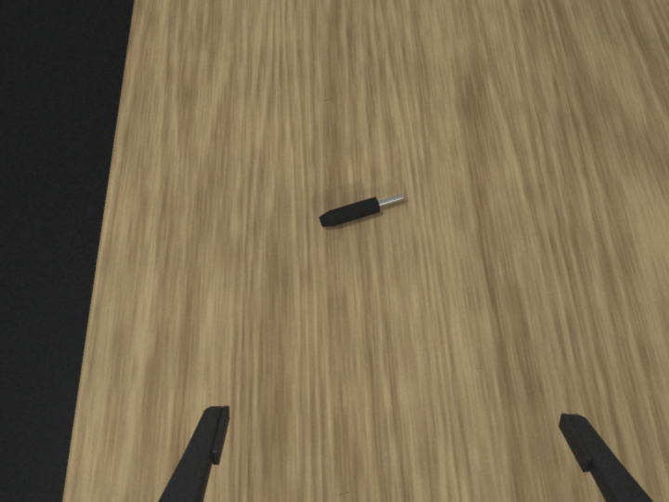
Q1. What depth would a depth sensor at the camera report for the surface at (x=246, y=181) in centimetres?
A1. 39.4 cm

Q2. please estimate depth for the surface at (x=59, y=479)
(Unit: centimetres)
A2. 117.2 cm

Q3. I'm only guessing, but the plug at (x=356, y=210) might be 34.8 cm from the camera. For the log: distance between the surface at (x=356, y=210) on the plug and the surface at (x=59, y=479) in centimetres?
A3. 108.2 cm

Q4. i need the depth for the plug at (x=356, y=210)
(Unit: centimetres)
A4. 37.4 cm

